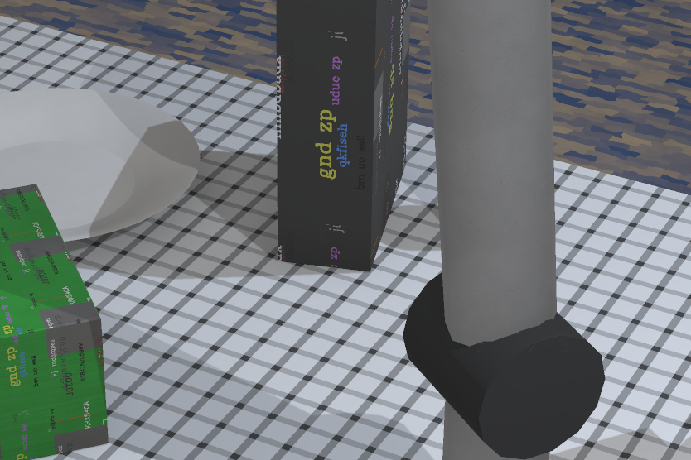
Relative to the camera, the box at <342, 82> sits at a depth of 137.1 centimetres.
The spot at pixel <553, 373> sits 108.1 centimetres from the camera.
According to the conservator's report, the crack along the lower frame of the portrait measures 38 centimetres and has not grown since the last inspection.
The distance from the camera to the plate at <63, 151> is 157.5 centimetres.
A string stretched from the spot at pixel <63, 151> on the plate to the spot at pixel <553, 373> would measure 60.5 centimetres.
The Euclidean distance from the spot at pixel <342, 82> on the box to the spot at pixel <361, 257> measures 13.6 centimetres.
